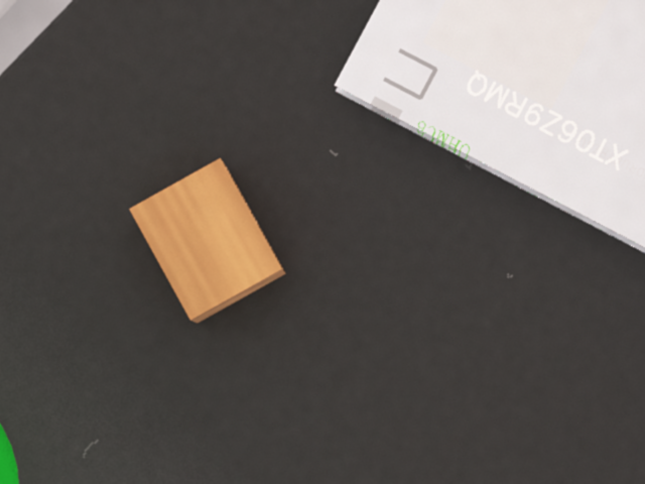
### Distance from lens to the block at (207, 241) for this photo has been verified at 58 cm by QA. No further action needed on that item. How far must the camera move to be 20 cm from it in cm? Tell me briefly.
That comes to 38 cm.

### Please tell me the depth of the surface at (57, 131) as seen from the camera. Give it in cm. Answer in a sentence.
The surface at (57, 131) has a depth from the camera of 60.5 cm.

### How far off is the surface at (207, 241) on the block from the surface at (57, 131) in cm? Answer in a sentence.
A straight line from the surface at (207, 241) on the block to the surface at (57, 131) would be 6.6 cm long.

